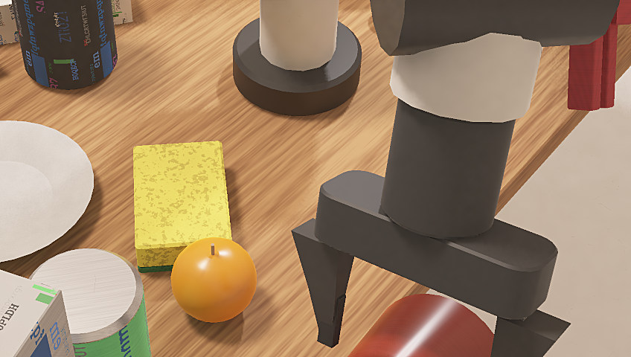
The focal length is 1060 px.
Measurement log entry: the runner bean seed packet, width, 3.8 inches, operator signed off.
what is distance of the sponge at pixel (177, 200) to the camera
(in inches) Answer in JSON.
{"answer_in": 32.1}
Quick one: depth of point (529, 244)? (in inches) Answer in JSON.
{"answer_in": 20.6}
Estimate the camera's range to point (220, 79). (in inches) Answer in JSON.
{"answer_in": 38}
